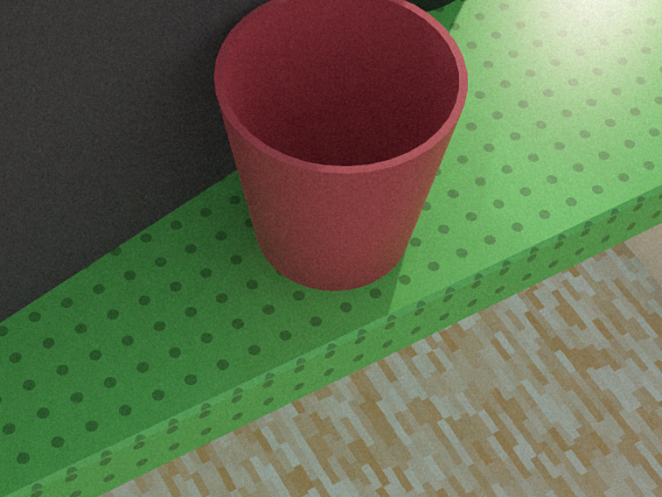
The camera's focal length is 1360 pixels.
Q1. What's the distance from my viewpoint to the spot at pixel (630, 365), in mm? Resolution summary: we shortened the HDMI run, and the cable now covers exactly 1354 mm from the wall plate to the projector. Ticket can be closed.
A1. 1383 mm.

